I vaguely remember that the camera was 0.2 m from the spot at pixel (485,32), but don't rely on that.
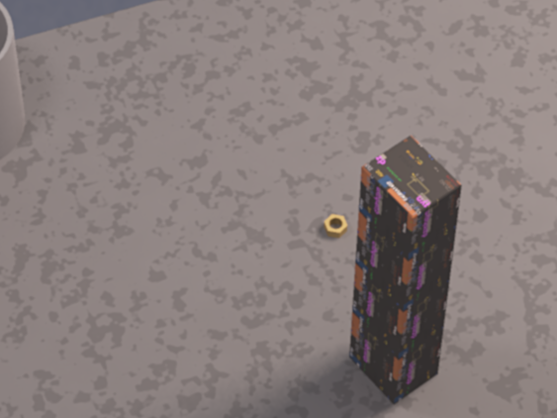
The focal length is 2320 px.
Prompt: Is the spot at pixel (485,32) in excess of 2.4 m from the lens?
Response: nope

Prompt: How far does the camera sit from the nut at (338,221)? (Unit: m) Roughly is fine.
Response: 1.5

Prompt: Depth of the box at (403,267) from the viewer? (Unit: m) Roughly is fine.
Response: 1.3

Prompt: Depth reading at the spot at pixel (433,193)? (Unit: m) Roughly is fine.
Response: 1.2

